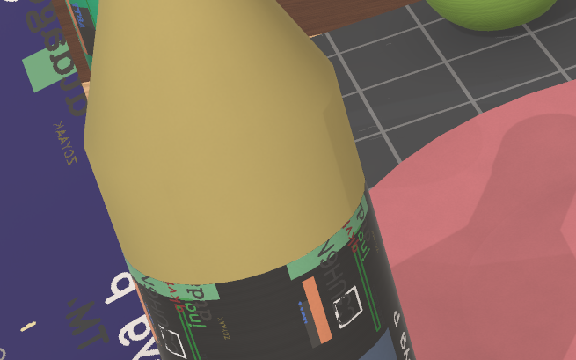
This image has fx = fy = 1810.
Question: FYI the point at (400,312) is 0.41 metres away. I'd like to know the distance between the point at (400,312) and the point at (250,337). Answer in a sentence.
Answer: I get 0.044 metres.

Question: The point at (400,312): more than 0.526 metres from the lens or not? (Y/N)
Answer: N.

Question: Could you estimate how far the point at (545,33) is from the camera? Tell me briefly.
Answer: 0.657 metres.

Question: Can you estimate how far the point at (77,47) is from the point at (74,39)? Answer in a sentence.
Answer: I get 0.025 metres.

